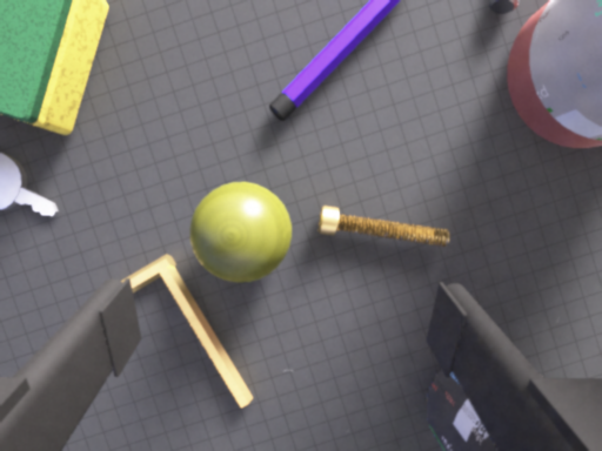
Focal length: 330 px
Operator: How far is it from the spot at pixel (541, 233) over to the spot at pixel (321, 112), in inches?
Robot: ~4.5 inches.
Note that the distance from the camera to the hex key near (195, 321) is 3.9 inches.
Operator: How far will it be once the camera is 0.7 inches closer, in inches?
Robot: 3.2 inches.
